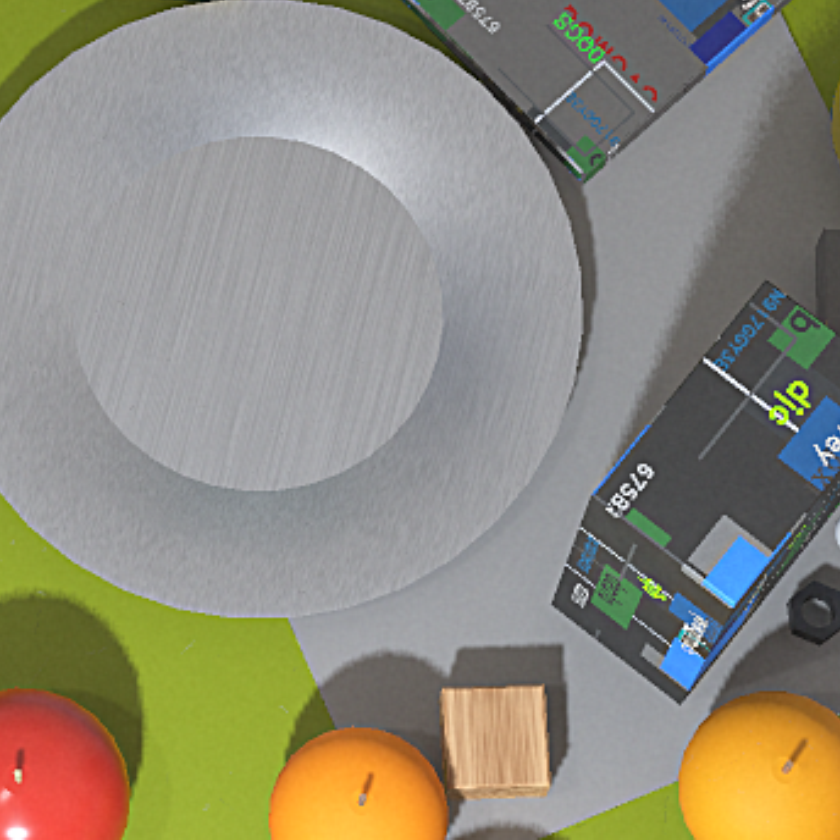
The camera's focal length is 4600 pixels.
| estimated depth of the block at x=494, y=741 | 1.63 metres |
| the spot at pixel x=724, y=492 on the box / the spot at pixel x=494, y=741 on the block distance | 0.17 metres |
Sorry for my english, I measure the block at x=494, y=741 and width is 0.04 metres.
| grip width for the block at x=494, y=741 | 0.04 metres |
